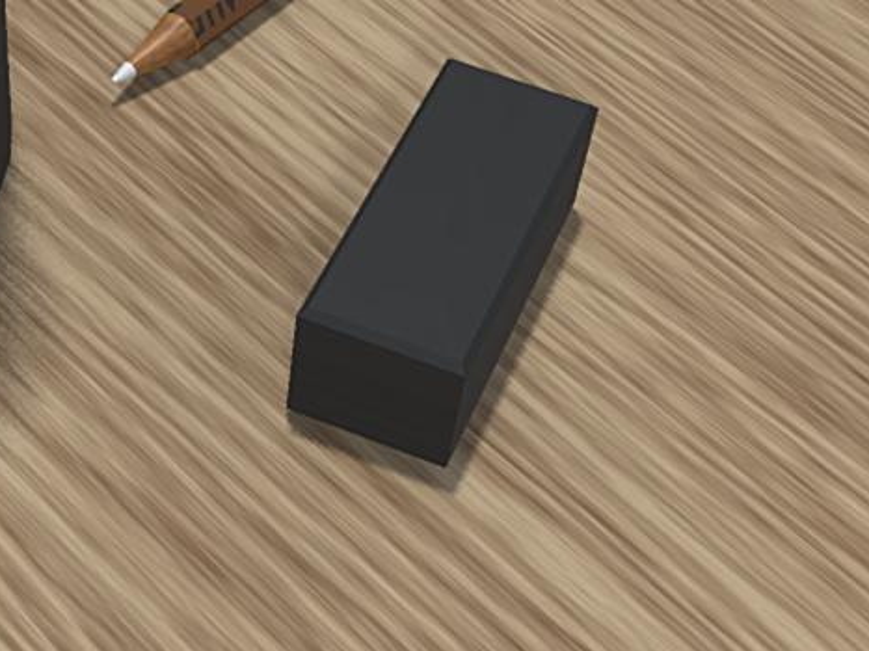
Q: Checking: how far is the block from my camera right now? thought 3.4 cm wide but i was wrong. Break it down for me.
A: Physical size ≈ 3.1 cm
Edges: (356, 216), (527, 299)
Size in the image = √((527 − 356)² + (299 − 216)²) = 190 px
Focal length ≈ 1910 px
Distance from the camera = focal length × physical size / size in the image = 1910 × 3.1 / 190 = 31.2 cm
